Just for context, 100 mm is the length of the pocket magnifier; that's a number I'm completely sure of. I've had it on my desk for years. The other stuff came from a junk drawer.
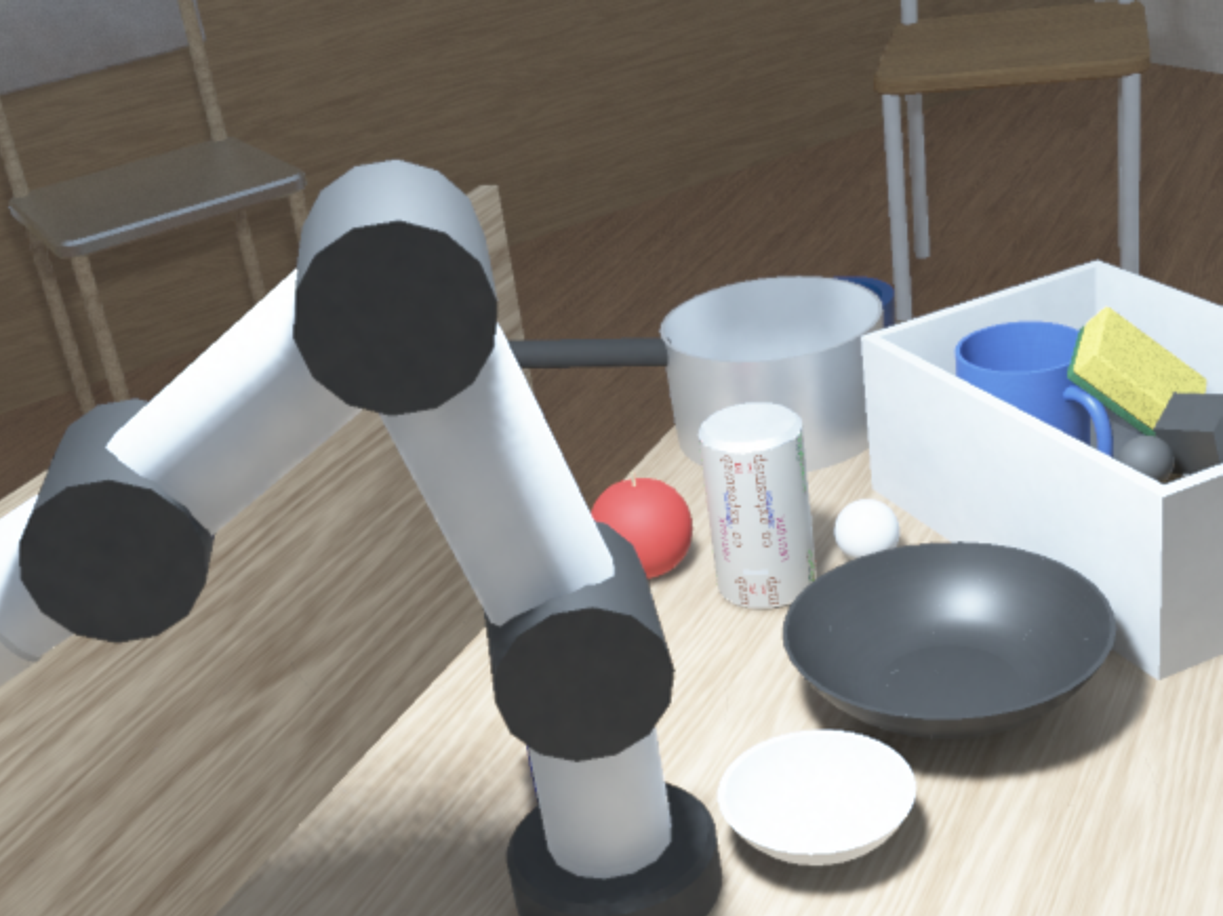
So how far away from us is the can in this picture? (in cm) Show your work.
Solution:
Actual size ≈ 13.1 cm
Edges: (747, 406), (772, 606)
Size in the image = √((772 - 747)² + (606 - 406)²) = 202 px
Focal length ≈ 1640 px
Distance from the camera = focal length × actual size / size in the image = 1640 × 13.1 / 202 = 106.4 cm
